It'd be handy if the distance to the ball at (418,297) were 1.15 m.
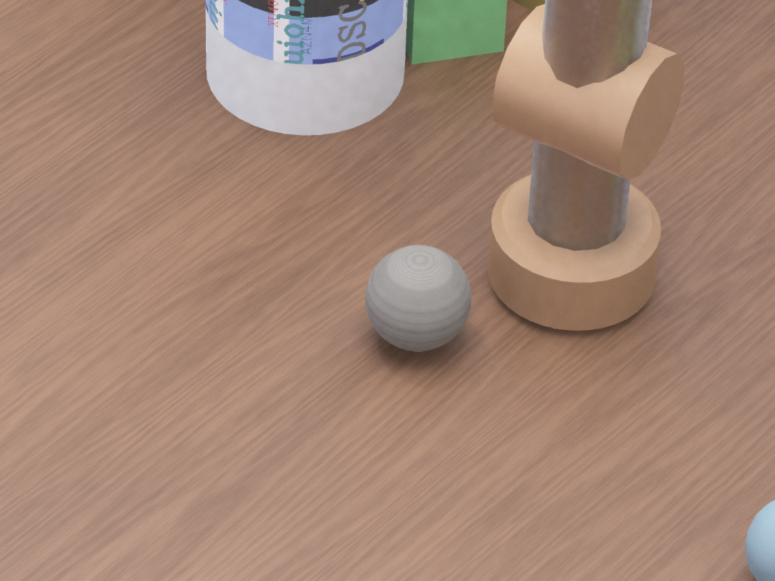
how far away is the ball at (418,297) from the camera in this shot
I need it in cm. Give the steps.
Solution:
True span ≈ 4.2 cm
Edges: (365, 297), (471, 297)
Apparent span = 471 − 365 = 106 px
Focal length ≈ 3250 px
Depth = focal length × true span ÷ apparent span = 3250 × 4.2 ÷ 106 = 128.8 cm
